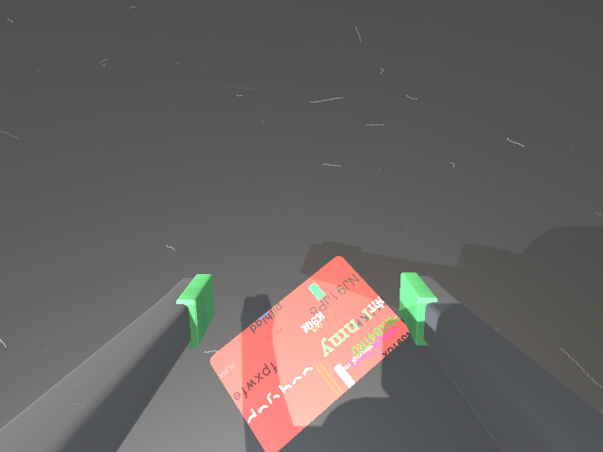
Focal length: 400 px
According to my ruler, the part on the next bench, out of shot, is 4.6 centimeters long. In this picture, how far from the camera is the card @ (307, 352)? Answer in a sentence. The distance between the lens and the card @ (307, 352) is 19.3 centimeters.
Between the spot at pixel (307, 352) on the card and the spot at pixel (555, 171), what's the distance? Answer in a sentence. In the real scene, the spot at pixel (307, 352) on the card and the spot at pixel (555, 171) are separated by 16.5 centimeters, point to point.
